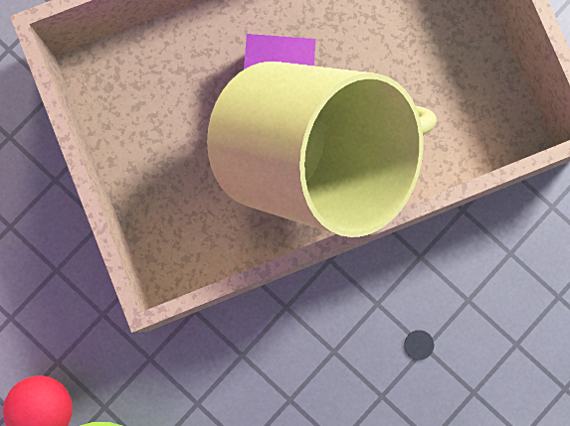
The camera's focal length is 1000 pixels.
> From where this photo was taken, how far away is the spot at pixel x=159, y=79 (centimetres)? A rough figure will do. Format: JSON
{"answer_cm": 66}
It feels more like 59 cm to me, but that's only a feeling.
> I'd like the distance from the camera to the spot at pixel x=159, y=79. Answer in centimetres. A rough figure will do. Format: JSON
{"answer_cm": 66}
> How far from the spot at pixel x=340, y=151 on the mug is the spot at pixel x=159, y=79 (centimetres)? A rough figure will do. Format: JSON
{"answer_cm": 14}
